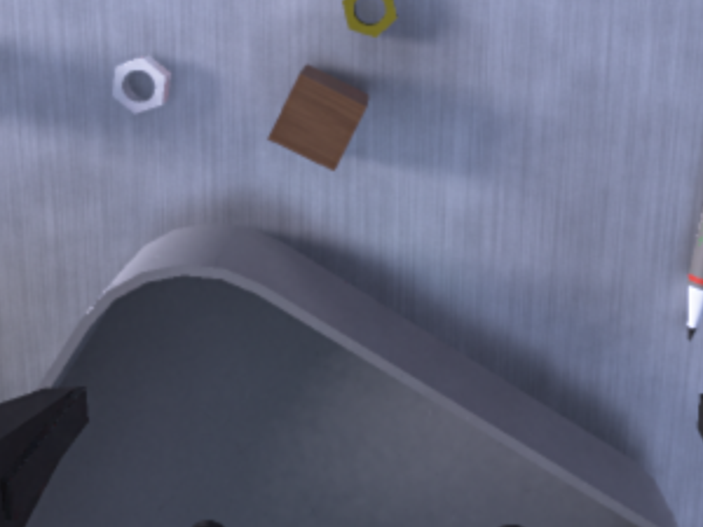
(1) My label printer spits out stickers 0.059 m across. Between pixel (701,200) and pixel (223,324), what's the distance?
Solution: 0.207 m.
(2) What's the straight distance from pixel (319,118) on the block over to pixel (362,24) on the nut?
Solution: 0.041 m.
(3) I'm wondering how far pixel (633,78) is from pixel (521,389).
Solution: 0.143 m.
